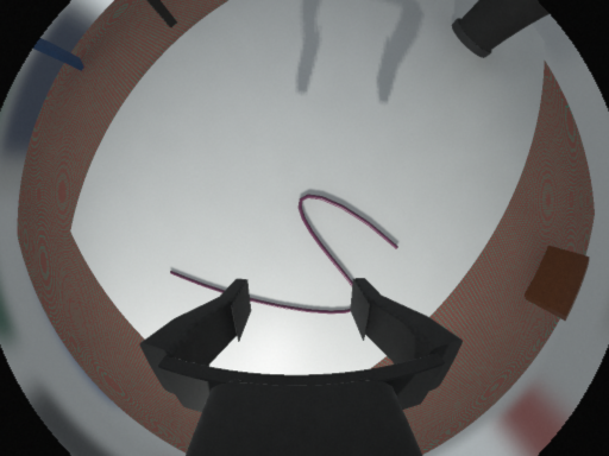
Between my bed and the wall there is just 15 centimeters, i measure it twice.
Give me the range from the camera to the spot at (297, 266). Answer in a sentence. The camera sees the spot at (297, 266) at a depth of 21.7 centimeters.
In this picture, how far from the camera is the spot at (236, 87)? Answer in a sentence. The z-distance from the camera to the spot at (236, 87) is 18.9 centimeters.
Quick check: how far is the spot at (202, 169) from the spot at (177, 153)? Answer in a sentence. The distance from the spot at (202, 169) to the spot at (177, 153) is 4.4 centimeters.
